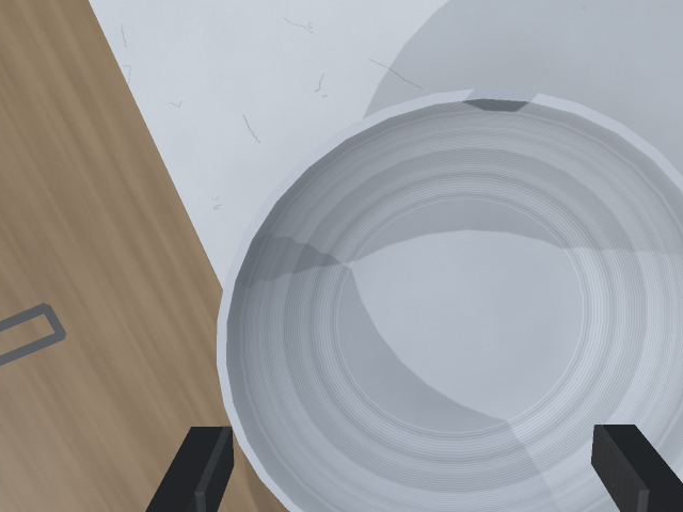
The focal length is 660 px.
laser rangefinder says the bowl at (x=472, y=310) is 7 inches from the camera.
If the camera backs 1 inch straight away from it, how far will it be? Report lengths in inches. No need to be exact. 8 inches
